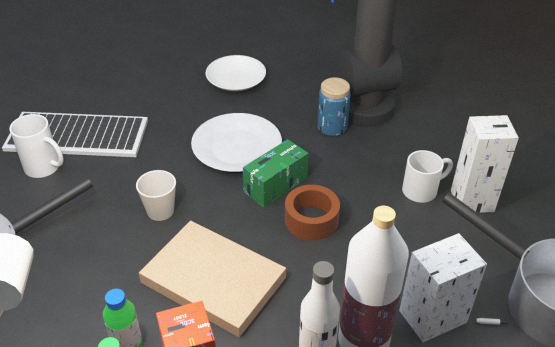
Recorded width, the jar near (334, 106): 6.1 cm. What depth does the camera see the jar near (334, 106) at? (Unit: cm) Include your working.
Real size = 6.1 cm, as given
Endpoints: (319, 105), (349, 108)
Apparent size = sqrt((349 - 319)^2 + (108 - 105)^2) = 30 px
Focal length ≈ 670 px
Depth = focal length * real size / apparent size = 670 * 6.1 / 30 = 136.2 cm
